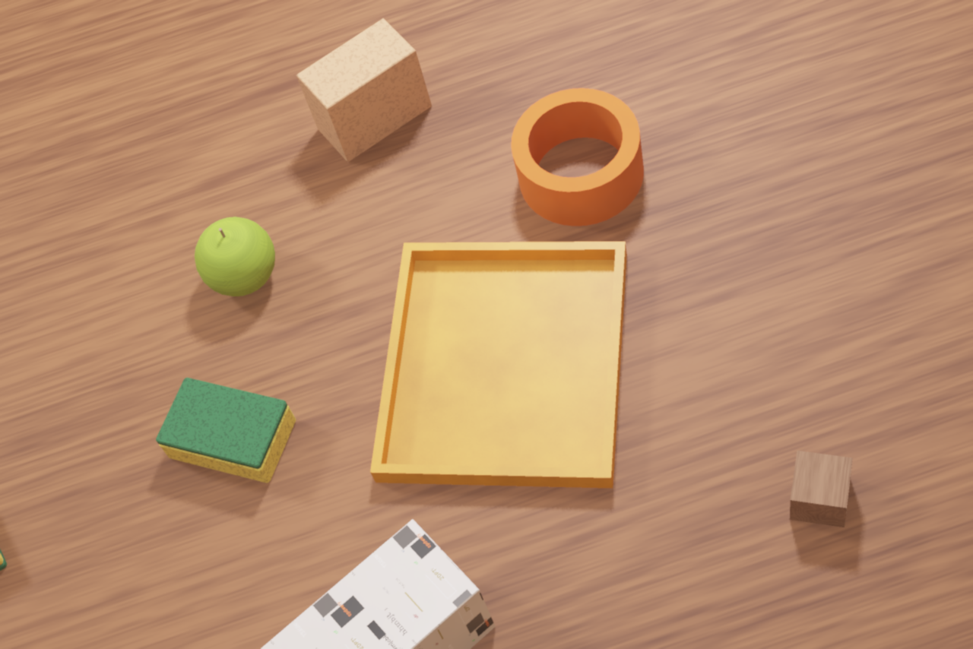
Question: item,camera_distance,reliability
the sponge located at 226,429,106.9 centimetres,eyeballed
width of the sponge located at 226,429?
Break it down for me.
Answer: Distance ≈ 116.2 cm
Opposite edges: (215, 469), (235, 389)
Size in pixels = √((235 − 215)² + (469 − 389)²) = 82 px
Focal length ≈ 1530 px
Real size = distance × size in pixels / focal length = 116.2 × 82 / 1530 = 6.2 cm
